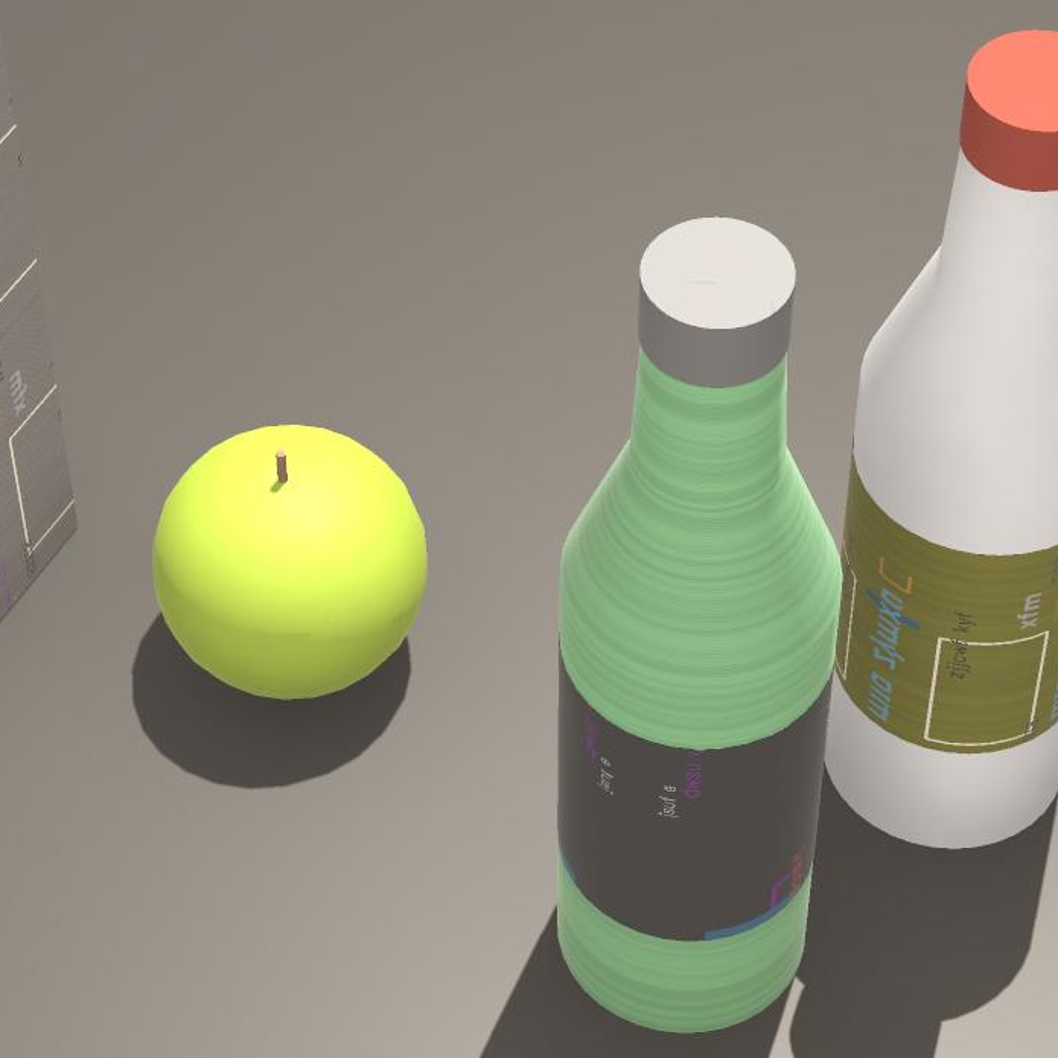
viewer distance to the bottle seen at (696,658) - 71.5 centimeters
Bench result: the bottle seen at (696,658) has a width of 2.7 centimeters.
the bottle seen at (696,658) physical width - 2.7 centimeters
